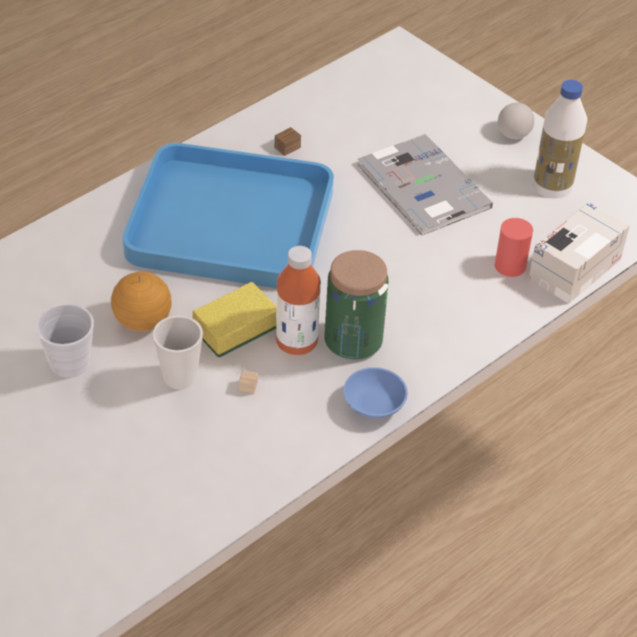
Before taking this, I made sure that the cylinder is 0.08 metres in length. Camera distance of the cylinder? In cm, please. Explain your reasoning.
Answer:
Real size = 8.0 cm (from the question)
Endpoints: (508, 276), (518, 218)
Size in pixels = √((518 - 508)² + (276 - 218)²) = 59 px
Focal length ≈ 1490 px
Distance = focal length · real size / size in pixels = 1490 · 8.0 / 59 = 202.0 cm
